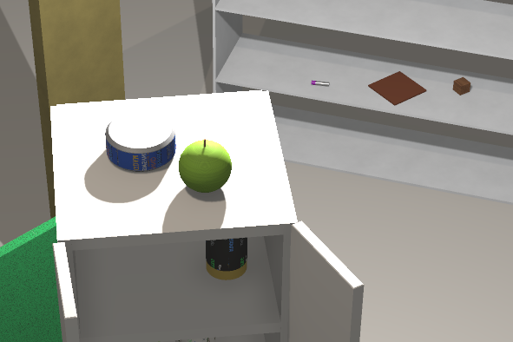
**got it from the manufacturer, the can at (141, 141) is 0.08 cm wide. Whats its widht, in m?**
It looks closer to 0.08 m, so I'd double-check that 0.08 cm.

